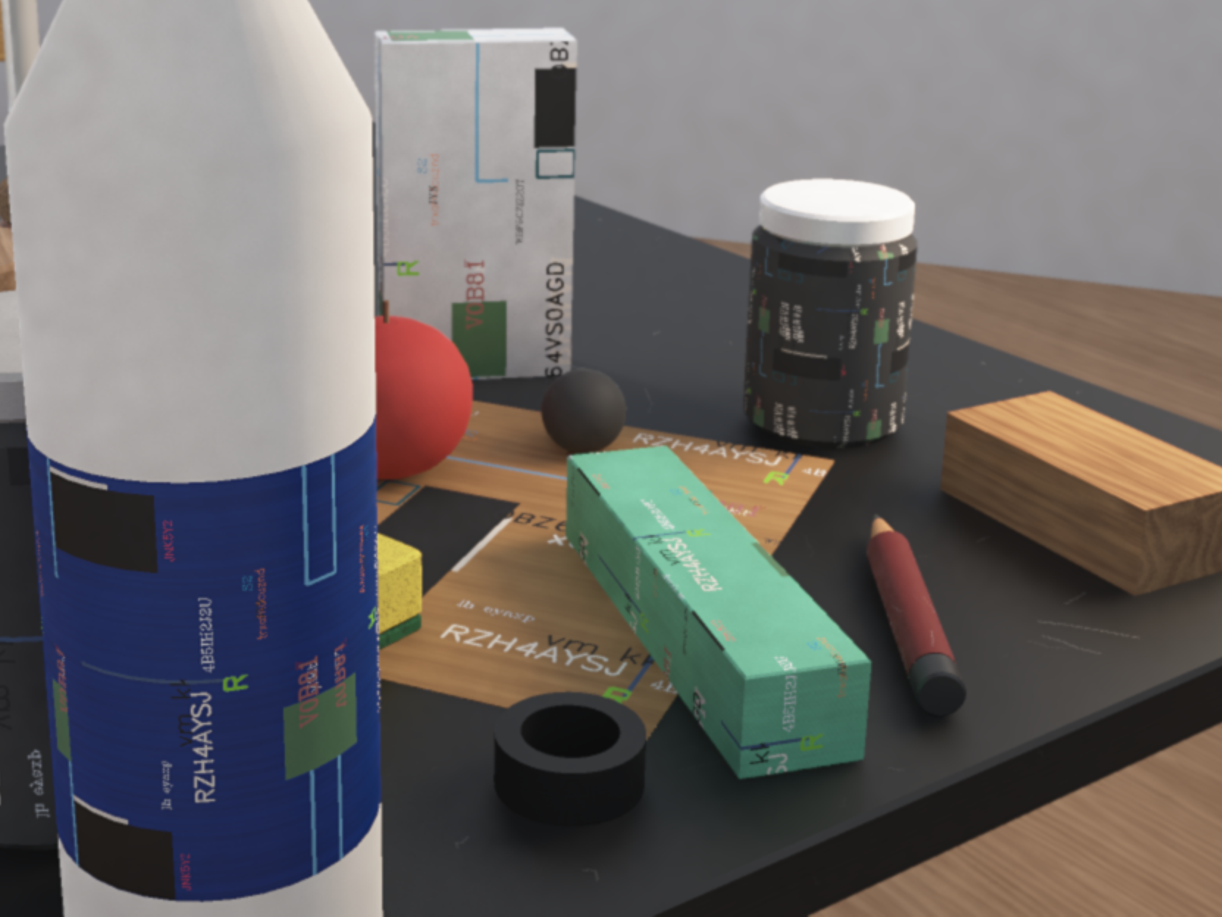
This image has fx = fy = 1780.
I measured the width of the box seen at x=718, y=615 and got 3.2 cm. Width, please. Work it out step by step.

Real size = 3.2 cm (your figure)
There's nothing to calculate: the width is 3.2 cm.
